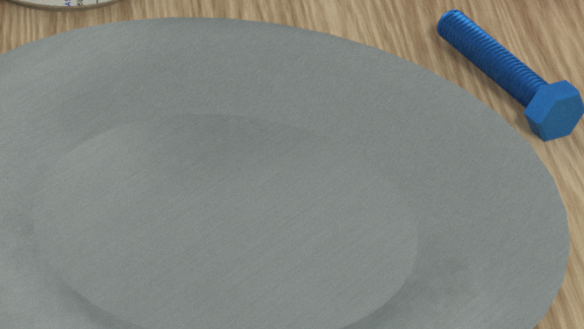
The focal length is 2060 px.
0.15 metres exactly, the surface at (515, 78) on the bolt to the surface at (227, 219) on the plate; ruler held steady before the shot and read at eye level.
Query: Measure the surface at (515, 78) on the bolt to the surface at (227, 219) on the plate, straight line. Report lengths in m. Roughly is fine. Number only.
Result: 0.15
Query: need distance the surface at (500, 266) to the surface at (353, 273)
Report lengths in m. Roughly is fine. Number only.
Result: 0.05
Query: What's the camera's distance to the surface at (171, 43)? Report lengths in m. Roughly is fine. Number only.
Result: 0.83
